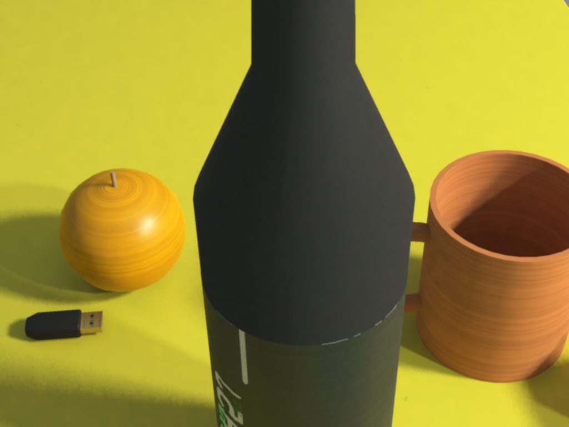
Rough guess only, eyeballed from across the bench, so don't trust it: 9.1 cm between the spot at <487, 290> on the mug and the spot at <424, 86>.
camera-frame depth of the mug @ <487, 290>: 44.7 cm
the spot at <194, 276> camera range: 55 cm
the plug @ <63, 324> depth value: 51.1 cm
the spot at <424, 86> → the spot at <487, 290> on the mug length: 27.5 cm
